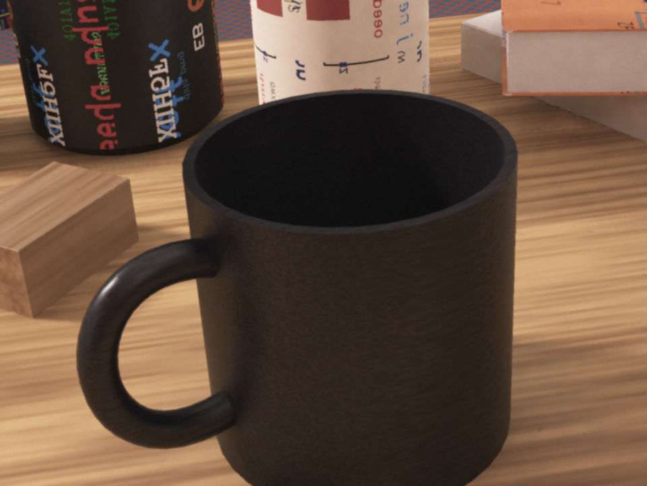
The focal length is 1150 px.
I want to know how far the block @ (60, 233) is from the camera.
39 centimeters.
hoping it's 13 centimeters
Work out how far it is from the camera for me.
39 centimeters.
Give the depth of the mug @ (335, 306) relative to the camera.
26.5 centimeters.
